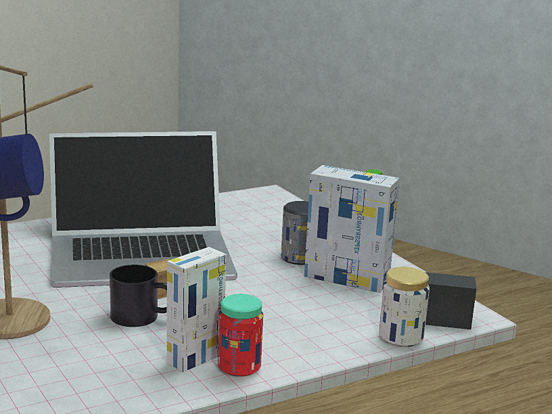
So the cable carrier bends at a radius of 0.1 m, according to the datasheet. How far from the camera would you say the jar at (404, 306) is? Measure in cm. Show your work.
Real size ~ 13.0 cm
Opposite edges: (399, 345), (408, 267)
Size in pixels = sqrt((408 - 399)**2 + (345 - 267)**2) = 79 px
Focal length ~ 950 px
Distance from the camera = focal length * real size / size in pixels = 950 * 13.0 / 79 = 156.3 cm
